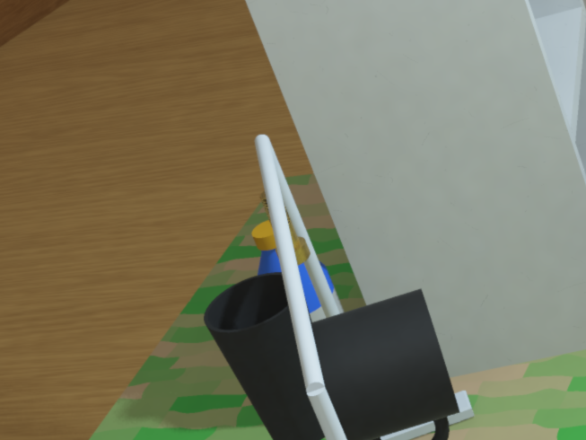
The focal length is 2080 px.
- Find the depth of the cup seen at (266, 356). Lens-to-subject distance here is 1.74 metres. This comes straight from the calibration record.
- 1.74 metres
